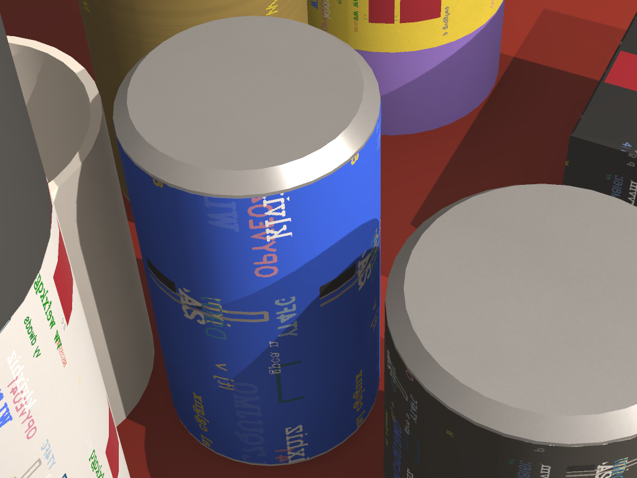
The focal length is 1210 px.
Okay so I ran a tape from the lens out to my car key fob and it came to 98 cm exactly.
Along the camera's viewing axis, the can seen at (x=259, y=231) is 29 cm out.
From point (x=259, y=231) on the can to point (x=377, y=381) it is 10 cm.
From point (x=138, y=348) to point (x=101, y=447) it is 11 cm.
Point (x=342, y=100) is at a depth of 29 cm.
